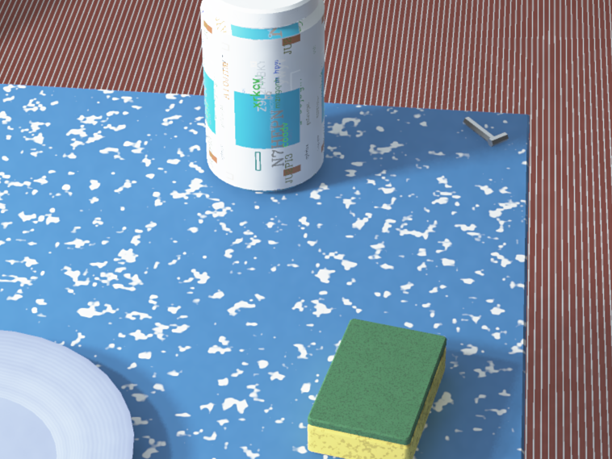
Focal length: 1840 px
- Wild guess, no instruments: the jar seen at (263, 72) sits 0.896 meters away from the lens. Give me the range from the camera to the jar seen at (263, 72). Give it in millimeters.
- approximately 1234 millimetres
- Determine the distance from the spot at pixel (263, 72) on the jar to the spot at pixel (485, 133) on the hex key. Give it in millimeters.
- approximately 201 millimetres
